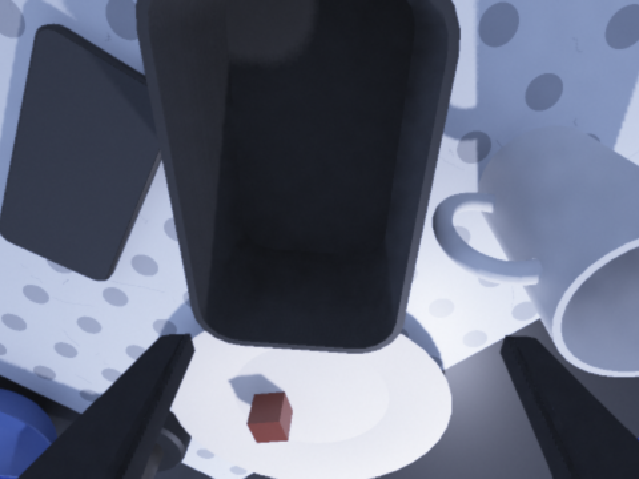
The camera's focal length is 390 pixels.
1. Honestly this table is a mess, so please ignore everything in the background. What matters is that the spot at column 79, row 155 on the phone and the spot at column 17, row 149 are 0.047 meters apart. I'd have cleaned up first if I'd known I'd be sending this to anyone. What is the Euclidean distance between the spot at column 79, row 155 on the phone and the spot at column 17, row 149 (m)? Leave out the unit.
0.047
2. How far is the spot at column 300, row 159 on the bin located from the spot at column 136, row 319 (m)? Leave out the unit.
0.259
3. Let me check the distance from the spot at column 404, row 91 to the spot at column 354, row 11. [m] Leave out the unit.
0.06
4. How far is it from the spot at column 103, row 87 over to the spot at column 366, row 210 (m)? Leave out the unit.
0.212
